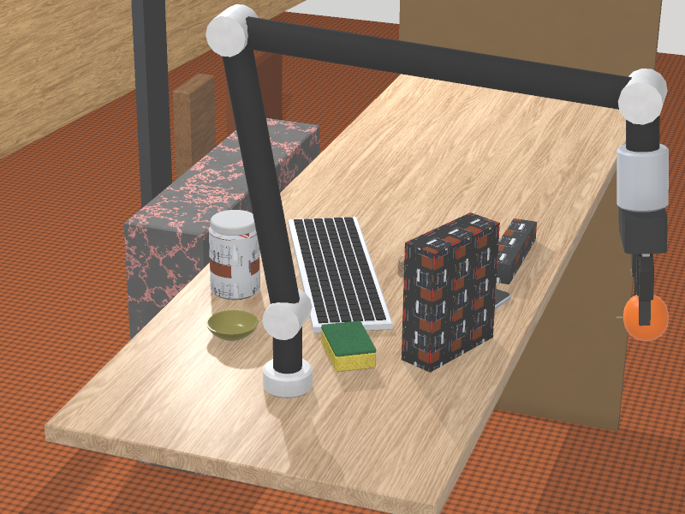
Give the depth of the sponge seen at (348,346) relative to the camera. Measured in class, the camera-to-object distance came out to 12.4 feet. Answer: 12.4 feet
